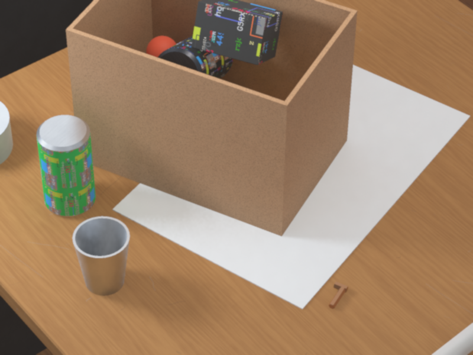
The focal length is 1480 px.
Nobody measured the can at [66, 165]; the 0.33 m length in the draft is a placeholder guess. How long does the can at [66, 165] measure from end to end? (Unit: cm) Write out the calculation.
Depth ~ 186.1 cm
Edge pixels: (61, 115), (70, 216)
Span in pixels = sqrt((70 - 61)**2 + (216 - 115)**2) = 101 px
Actual span = depth * span in pixels / focal length = 186.1 * 101 / 1480 = 12.7 cm
